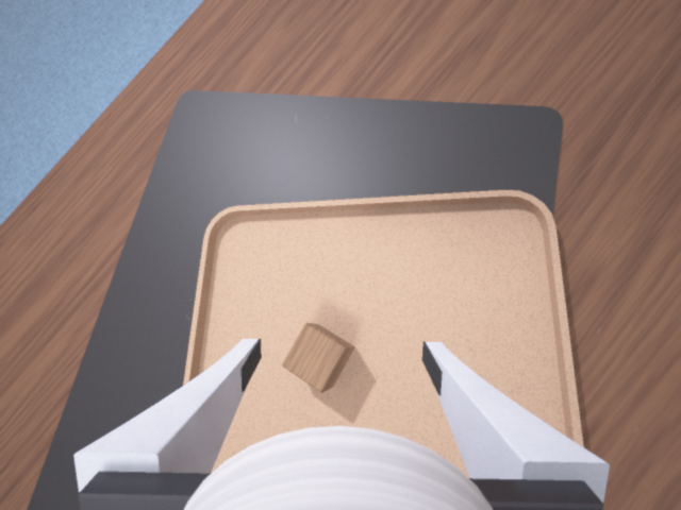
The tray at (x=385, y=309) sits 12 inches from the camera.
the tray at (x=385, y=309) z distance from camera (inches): 12
